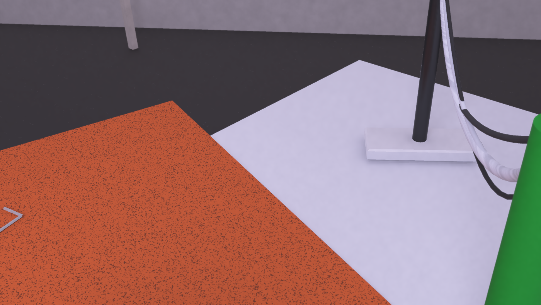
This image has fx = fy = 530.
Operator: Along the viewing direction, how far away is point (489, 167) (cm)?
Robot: Approximately 34.3 cm
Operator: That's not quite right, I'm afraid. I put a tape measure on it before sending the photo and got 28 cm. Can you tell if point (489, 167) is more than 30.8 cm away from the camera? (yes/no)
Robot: No
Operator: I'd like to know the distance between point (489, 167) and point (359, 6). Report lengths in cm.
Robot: Approximately 194.6 cm
